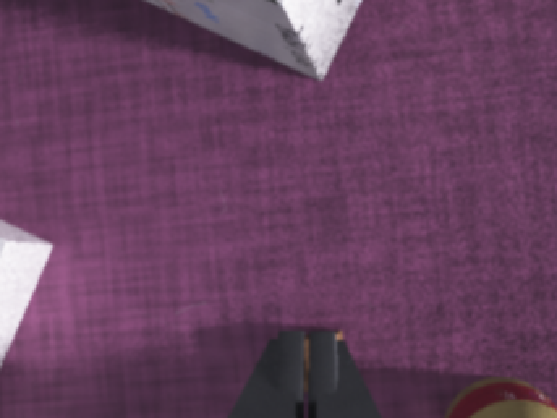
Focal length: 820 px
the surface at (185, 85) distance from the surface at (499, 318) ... 158 millimetres.
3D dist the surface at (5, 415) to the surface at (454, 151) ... 216 millimetres.
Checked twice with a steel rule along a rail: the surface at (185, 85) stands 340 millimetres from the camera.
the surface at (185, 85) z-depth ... 340 millimetres.
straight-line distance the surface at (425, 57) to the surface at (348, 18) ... 34 millimetres.
